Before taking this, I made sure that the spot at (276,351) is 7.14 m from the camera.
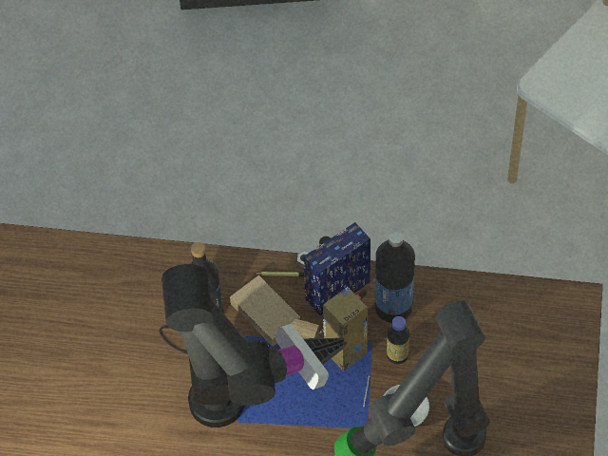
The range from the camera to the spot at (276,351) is 7.14 m.
